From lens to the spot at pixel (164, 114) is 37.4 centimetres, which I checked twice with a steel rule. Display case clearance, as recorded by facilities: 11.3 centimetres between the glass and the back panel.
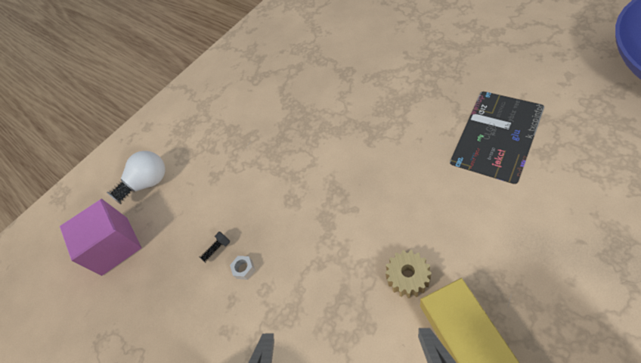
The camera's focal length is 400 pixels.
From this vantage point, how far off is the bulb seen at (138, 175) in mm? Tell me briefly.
309 mm.

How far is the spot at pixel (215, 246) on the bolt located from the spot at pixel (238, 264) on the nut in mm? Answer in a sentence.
I get 22 mm.

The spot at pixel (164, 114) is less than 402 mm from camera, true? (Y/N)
Y

